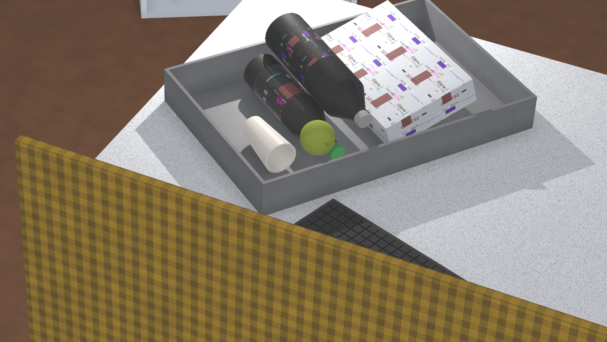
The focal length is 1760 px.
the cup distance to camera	3.25 m.
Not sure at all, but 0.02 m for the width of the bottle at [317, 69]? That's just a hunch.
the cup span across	0.06 m.
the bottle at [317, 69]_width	0.09 m.
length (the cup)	0.12 m.
